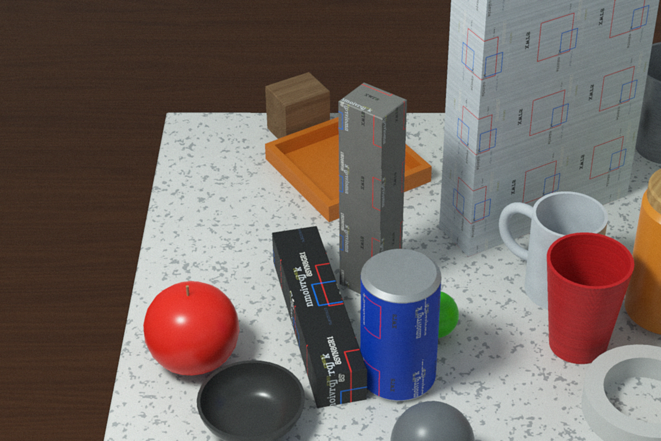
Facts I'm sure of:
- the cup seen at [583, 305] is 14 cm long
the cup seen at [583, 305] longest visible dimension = 14 cm.
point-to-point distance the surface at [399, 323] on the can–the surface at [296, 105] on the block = 48.7 cm.
